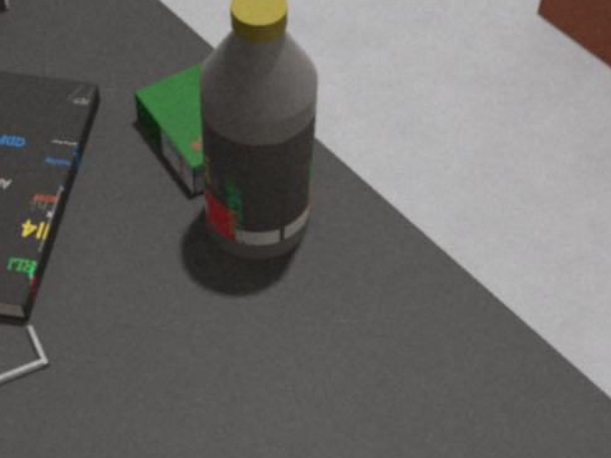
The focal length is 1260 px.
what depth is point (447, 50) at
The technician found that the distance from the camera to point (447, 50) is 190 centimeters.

190 centimeters

